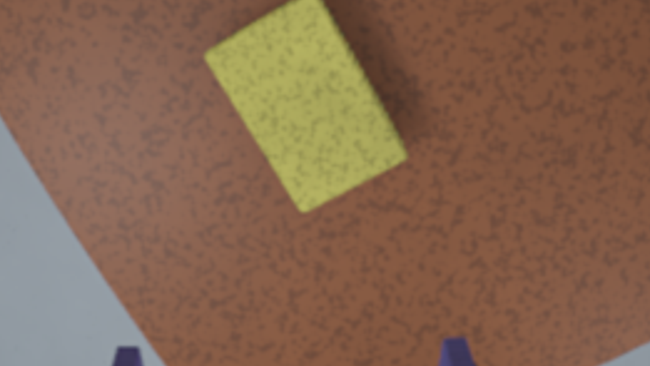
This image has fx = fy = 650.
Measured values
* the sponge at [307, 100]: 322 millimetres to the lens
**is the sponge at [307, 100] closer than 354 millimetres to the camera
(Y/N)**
Y.

